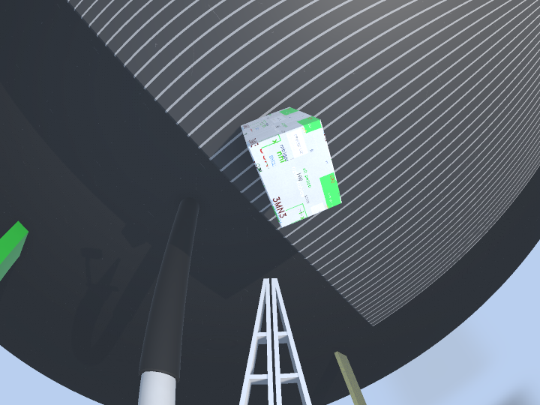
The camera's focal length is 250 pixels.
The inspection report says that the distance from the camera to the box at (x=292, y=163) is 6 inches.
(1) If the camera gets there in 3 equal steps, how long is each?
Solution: 2 inches
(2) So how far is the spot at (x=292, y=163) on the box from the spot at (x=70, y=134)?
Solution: 43.7 inches
